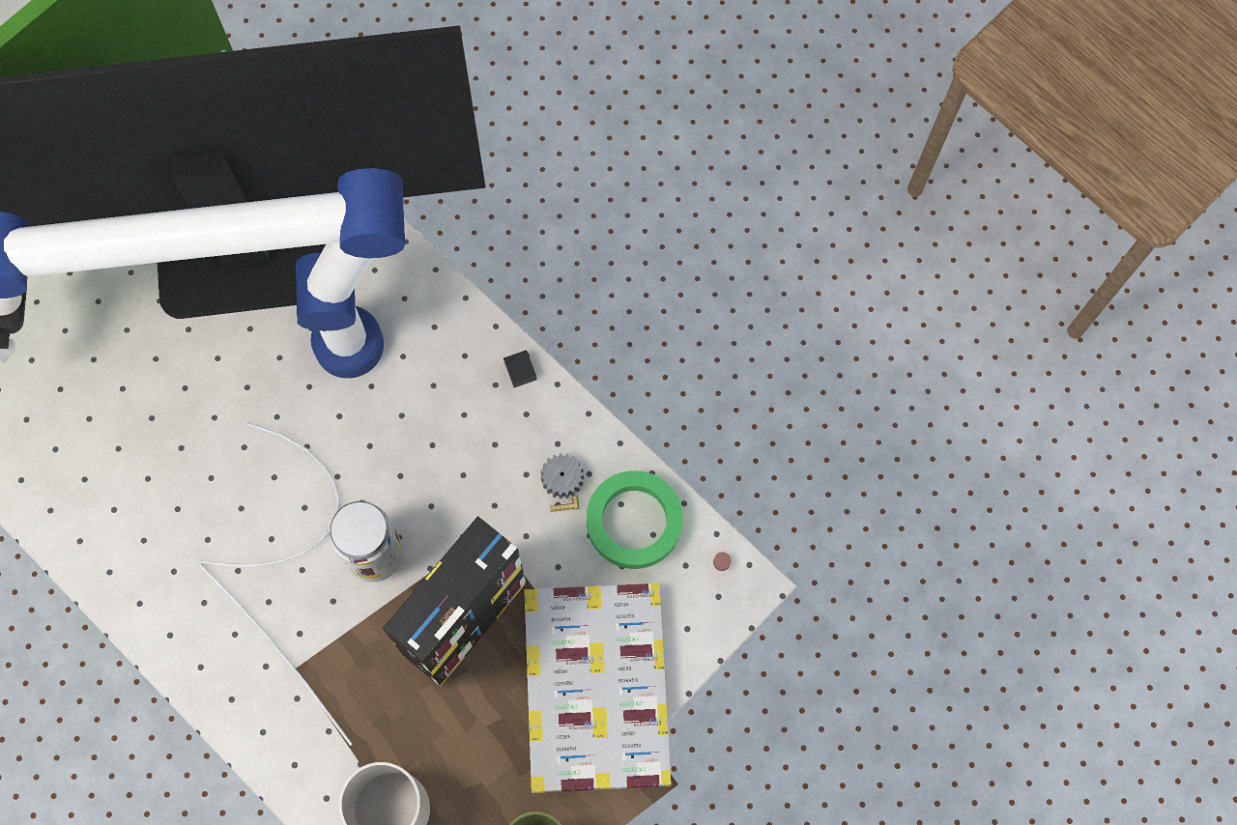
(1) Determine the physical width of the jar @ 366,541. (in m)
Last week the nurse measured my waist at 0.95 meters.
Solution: 0.07 meters
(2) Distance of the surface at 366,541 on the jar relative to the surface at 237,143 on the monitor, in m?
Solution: 0.45 meters
